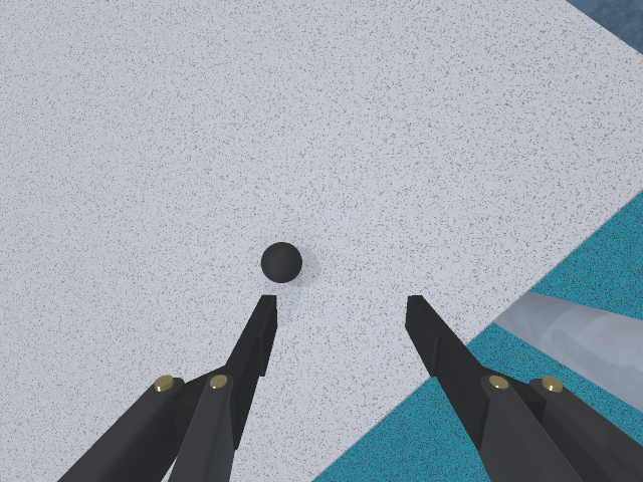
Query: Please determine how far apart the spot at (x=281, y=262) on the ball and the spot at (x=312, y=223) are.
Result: ~5.7 cm.
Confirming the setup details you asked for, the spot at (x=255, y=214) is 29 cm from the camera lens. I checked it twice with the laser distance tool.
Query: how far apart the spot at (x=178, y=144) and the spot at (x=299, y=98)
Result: ~13.9 cm.
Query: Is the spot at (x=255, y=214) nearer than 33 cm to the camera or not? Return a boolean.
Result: True
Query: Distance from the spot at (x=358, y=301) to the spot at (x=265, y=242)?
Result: ~10.6 cm.
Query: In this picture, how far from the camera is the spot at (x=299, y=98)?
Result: ~28.6 cm.
